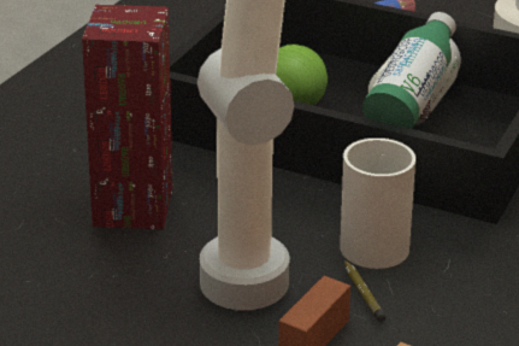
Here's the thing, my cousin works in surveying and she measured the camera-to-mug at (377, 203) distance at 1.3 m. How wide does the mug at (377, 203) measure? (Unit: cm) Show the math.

Distance from the camera ≈ 130.0 cm (your figure)
Endpoints: (342, 202), (411, 205)
Size in the image = √((411 - 342)² + (205 - 202)²) = 69 px
Focal length ≈ 1440 px
Actual size = distance from the camera × size in the image / focal length = 130.0 × 69 / 1440 = 6.2 cm
